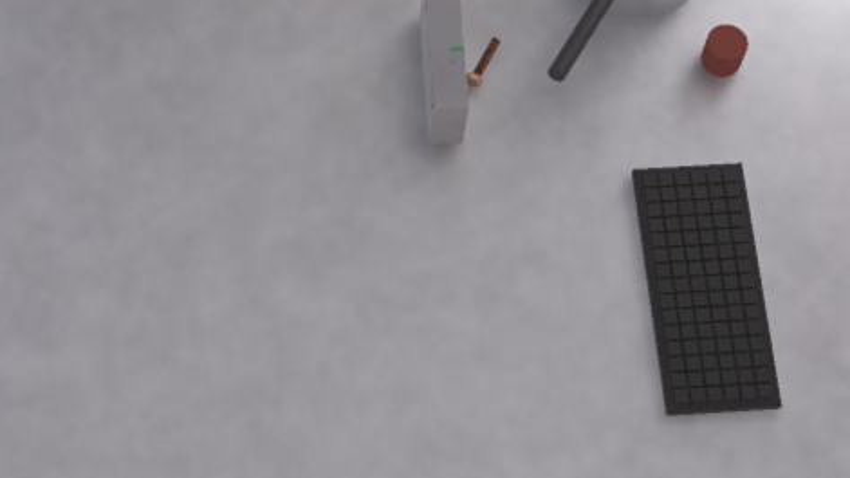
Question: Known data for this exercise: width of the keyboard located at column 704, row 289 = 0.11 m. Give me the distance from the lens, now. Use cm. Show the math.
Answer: Real size ≈ 11.0 cm, as given
Opposite edges: (650, 297), (759, 281)
Size in pixels = √((759 − 650)² + (297 − 281)²) = 110 px
Focal length ≈ 2280 px
Distance from the camera = focal length × real size ÷ size in pixels = 2280 × 11.0 ÷ 110 = 228.0 cm
